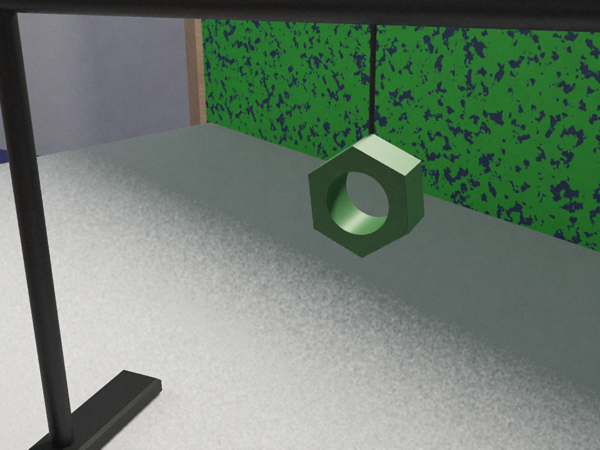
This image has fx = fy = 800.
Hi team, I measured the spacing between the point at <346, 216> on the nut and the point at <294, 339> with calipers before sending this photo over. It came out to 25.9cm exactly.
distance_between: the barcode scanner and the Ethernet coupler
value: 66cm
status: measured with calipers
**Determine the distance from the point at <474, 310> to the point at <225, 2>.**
35.4cm

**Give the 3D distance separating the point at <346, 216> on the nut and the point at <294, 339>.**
25.9cm

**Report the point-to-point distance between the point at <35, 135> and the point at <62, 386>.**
318.1cm

